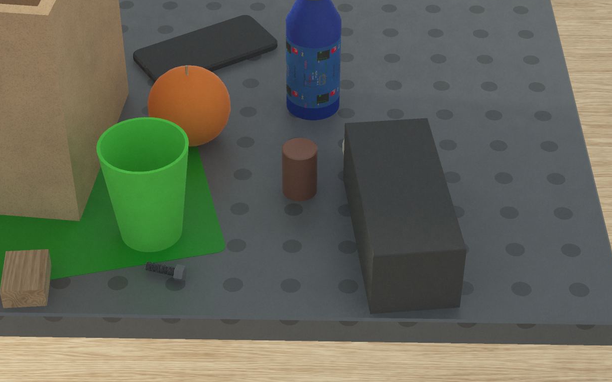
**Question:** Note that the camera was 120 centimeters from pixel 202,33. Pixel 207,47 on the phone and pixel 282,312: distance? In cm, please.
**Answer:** 34.8

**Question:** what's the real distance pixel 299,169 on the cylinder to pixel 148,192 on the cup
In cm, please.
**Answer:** 13.5

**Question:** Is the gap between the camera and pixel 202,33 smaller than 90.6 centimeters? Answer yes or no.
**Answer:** no

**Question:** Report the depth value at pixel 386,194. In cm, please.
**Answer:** 94

